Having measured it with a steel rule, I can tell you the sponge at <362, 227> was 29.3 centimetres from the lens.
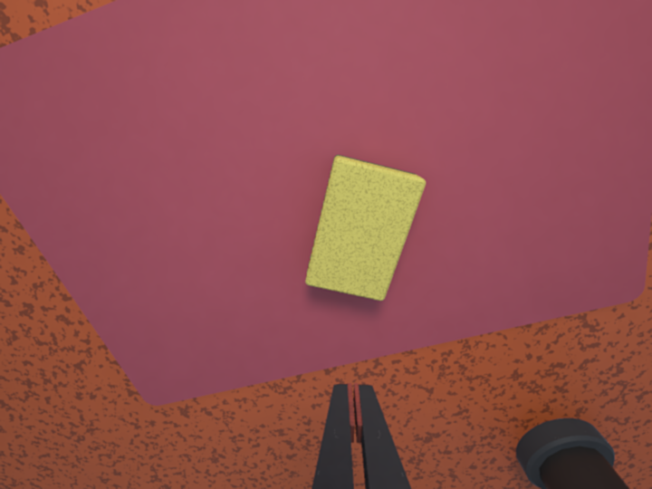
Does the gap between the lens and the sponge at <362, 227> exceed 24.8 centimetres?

yes

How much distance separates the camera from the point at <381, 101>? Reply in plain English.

28.4 centimetres from the camera.

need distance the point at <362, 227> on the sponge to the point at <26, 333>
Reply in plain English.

It comes to 45.2 centimetres.

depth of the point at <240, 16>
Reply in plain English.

It's 26.1 centimetres away.

